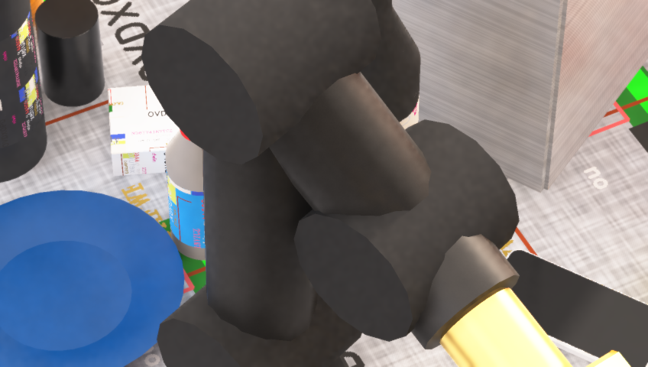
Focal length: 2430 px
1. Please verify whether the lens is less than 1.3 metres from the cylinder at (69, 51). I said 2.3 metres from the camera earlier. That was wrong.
no
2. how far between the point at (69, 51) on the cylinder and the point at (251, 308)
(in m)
0.4 metres or so.
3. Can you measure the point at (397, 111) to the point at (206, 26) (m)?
About 0.4 metres apart.
